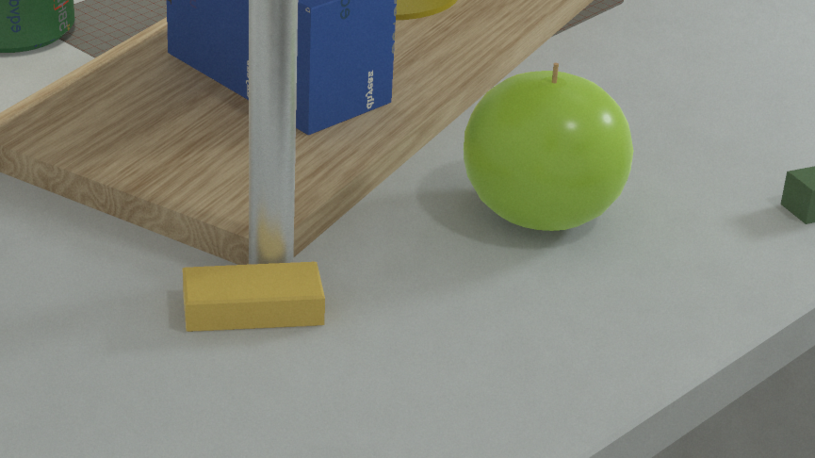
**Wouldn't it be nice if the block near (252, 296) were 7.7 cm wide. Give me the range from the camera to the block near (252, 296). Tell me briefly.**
Around 68.1 cm.

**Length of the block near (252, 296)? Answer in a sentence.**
It measures roughly 6.5 cm.

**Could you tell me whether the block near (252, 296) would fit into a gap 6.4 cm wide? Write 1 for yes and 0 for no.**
1

